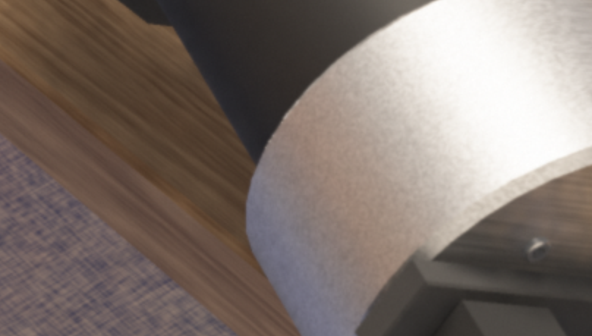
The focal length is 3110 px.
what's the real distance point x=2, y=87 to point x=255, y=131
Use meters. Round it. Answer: 0.23
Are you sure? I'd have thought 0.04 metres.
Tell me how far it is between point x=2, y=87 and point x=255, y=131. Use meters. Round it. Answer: 0.23
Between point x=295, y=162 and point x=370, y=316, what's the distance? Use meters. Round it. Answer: 0.04
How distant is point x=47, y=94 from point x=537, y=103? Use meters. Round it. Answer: 0.26
